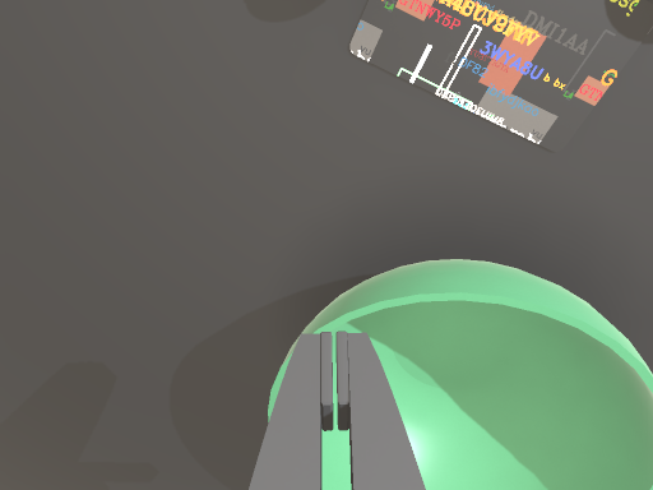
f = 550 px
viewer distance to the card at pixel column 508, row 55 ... 0.187 m.
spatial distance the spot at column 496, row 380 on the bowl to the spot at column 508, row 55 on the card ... 0.149 m.
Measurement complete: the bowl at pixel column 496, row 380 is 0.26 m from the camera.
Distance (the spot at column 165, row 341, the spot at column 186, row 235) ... 0.072 m.
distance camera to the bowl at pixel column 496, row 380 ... 0.26 m.
